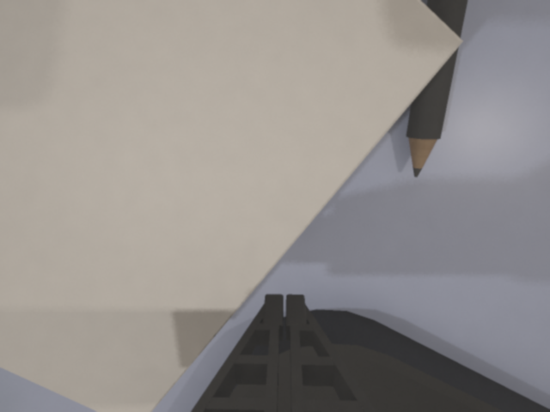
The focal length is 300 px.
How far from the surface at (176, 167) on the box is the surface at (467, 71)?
around 123 millimeters
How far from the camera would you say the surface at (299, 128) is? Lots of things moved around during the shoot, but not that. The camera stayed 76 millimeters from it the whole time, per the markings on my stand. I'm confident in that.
76 millimeters
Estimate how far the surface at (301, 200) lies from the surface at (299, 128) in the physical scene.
around 19 millimeters
